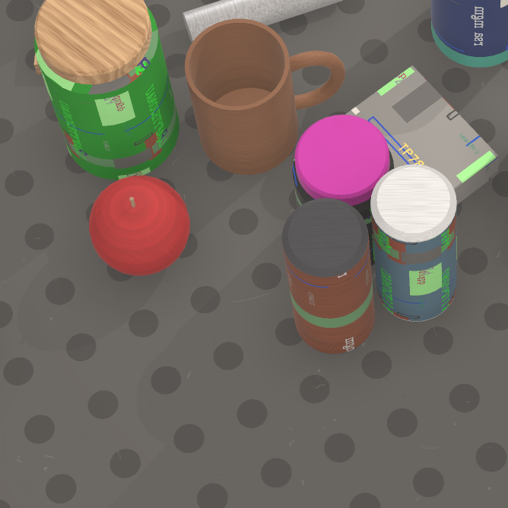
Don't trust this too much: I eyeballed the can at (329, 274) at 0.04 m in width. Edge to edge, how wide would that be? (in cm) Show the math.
Depth ≈ 136.4 cm
Edge pixels: (288, 280), (371, 271)
Size in pixels = √((371 − 288)² + (280 − 271)²) = 83 px
Focal length ≈ 2200 px
Real size = depth × size in pixels / focal length = 136.4 × 83 / 2200 = 5.1 cm
